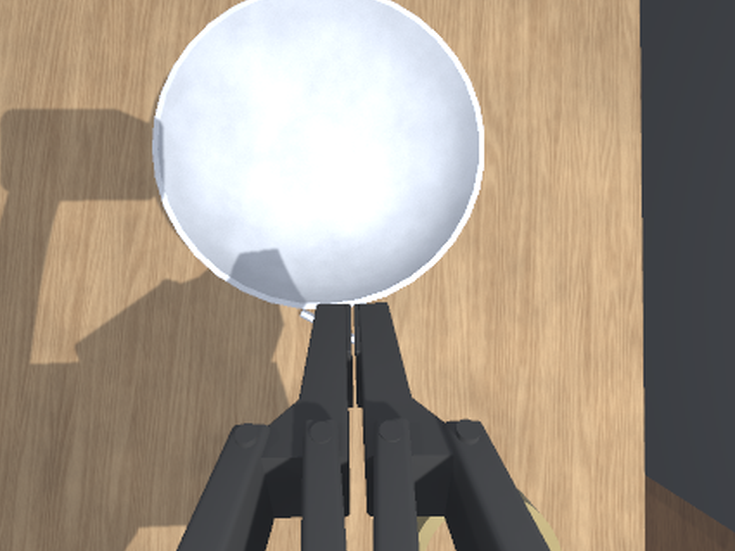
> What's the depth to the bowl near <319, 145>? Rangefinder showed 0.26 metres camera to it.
0.26 metres
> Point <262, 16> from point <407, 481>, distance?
~0.242 metres
